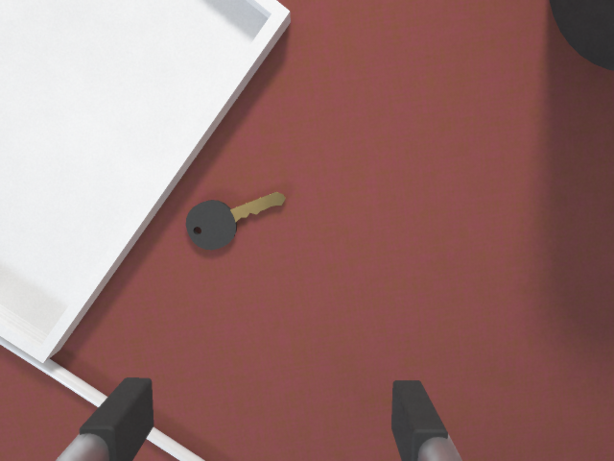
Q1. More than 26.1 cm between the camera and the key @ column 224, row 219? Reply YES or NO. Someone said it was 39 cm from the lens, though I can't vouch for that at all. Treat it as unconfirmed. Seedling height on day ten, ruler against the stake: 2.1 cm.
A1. NO.

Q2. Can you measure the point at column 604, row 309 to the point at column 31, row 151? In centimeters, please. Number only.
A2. 29.8

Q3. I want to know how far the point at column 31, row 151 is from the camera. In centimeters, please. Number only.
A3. 19.7

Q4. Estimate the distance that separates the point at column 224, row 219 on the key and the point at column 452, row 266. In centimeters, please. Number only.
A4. 11.8

